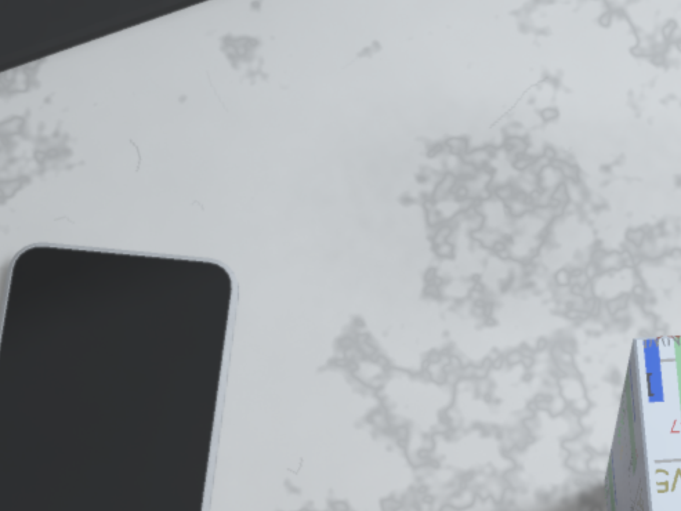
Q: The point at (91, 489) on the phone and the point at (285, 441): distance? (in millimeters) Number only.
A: 65
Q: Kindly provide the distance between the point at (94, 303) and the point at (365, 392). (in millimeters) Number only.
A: 95
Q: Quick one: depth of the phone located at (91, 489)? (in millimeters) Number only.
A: 895
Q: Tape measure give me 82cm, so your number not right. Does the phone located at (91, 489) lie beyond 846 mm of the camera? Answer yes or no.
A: no
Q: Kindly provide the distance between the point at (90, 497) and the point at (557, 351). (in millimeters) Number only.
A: 148
